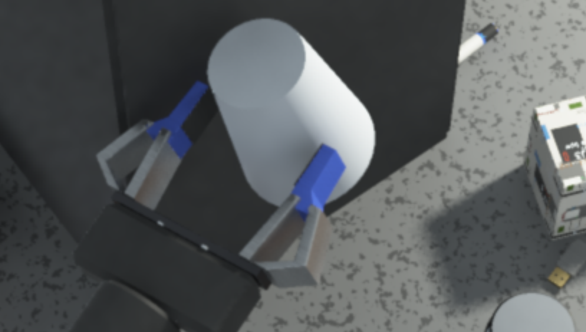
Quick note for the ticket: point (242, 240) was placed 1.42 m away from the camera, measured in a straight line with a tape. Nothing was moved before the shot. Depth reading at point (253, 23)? Approximately 1.16 m.
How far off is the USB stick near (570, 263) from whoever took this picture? Approximately 1.46 m.
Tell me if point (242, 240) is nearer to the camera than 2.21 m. Yes.
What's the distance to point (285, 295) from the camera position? Approximately 1.45 m.
